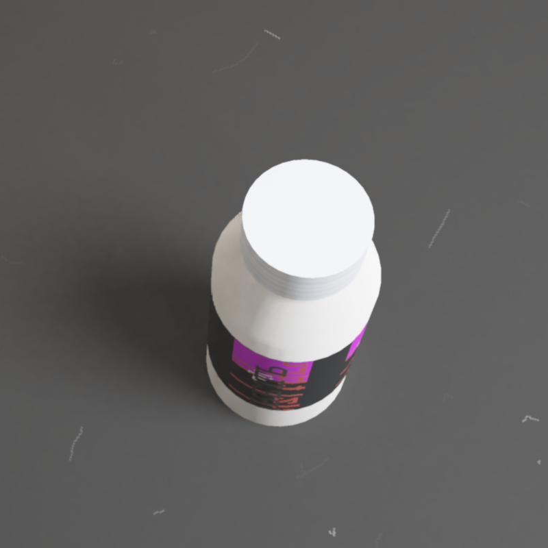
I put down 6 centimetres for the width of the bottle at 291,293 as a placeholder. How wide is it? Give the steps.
Depth ≈ 27.5 cm
Opposite edges: (212, 261), (367, 323)
Size in pixels = √((367 − 212)² + (323 − 261)²) = 167 px
Focal length ≈ 1120 px
Actual size = depth × size in pixels / focal length = 27.5 × 167 / 1120 = 4.1 cm
